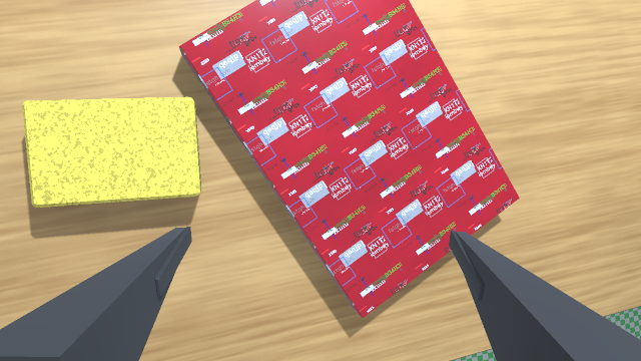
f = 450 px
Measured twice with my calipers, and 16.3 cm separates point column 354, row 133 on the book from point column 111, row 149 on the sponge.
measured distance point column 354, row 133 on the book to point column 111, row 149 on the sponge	16.3 cm
